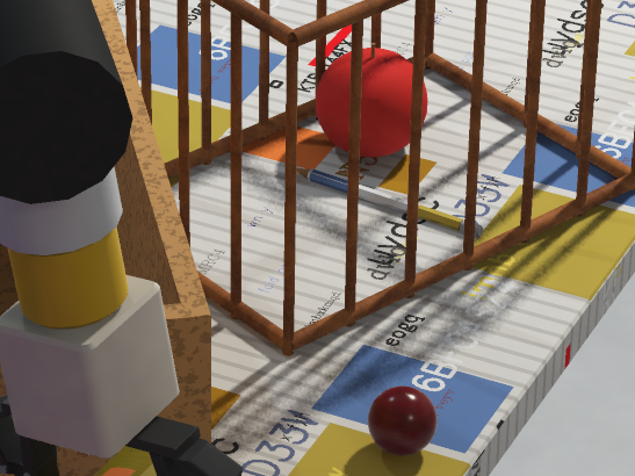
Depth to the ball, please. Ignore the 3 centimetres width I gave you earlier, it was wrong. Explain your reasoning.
Physical size: about 3.9 cm
Edges: (368, 420), (437, 420)
Size in the image = 437 - 368 = 69 px
Focal length: about 3260 px
Depth = focal length * physical size / size in the image = 3260 * 3.9 / 69 = 184.3 cm
